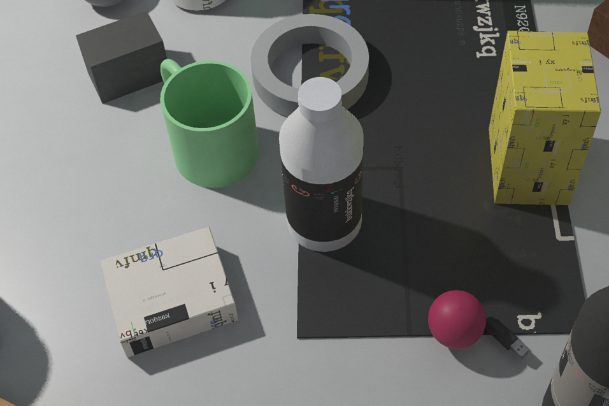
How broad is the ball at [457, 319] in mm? 42 millimetres.
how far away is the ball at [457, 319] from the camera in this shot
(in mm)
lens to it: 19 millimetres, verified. That 19 millimetres doesn't fit this picture. I'd estimate 695 millimetres.
